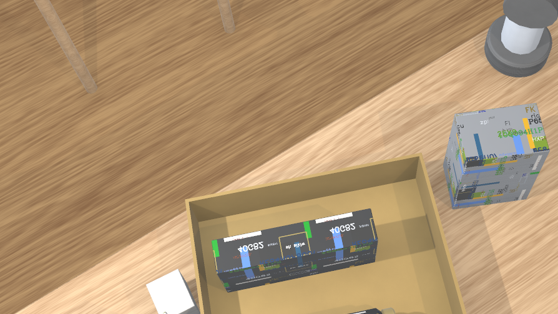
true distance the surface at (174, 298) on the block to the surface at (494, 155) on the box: 41.2 centimeters
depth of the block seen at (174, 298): 102.8 centimeters
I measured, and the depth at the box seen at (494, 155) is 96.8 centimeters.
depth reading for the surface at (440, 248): 103.5 centimeters
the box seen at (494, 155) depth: 96.8 centimeters
